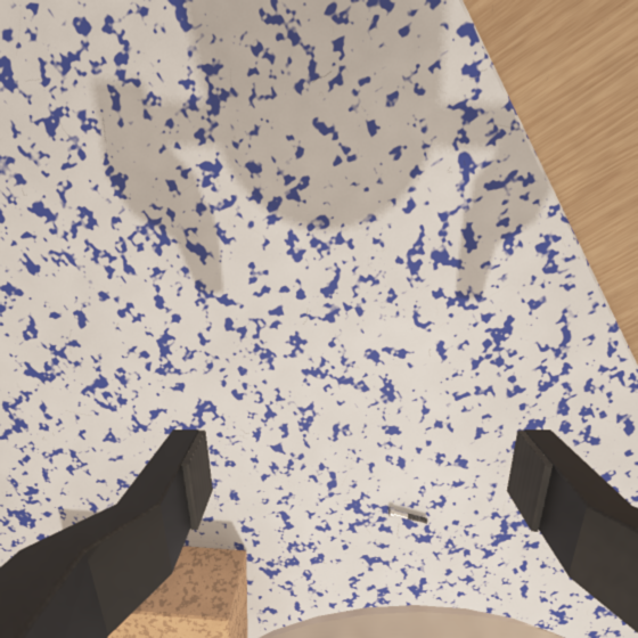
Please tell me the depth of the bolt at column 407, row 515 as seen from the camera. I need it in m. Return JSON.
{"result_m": 0.195}
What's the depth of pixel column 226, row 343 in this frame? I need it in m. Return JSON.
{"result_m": 0.177}
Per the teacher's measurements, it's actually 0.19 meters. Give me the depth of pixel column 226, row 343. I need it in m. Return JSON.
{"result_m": 0.19}
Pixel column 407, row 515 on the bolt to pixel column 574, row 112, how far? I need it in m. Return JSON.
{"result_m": 0.866}
